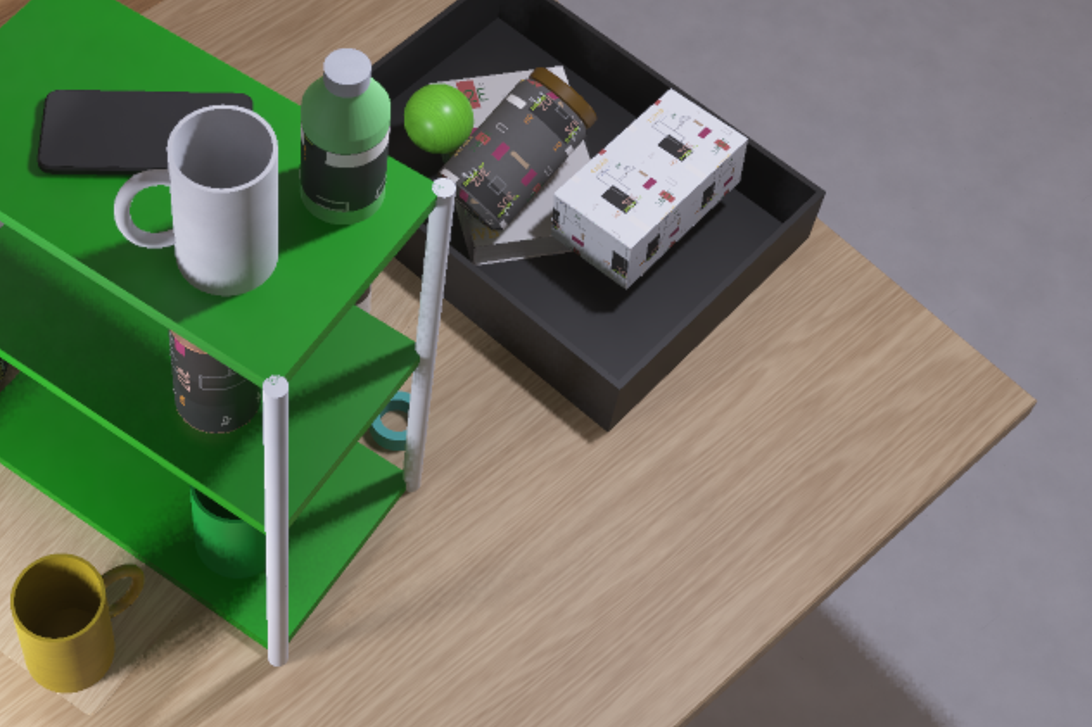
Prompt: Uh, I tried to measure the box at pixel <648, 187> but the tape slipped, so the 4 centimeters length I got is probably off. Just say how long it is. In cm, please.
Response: 18

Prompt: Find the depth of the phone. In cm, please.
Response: 131

